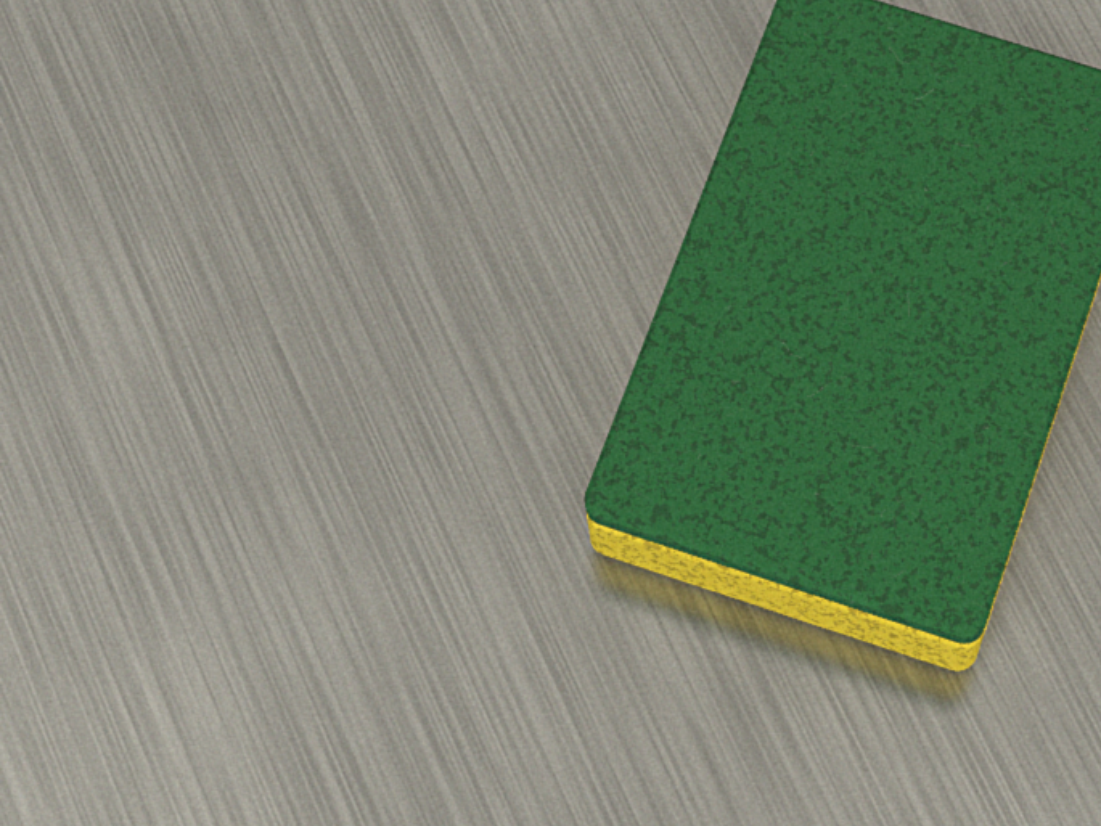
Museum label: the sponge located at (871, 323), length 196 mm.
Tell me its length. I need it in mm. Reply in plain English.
The span of the sponge located at (871, 323) along its longest direction is 196 mm.
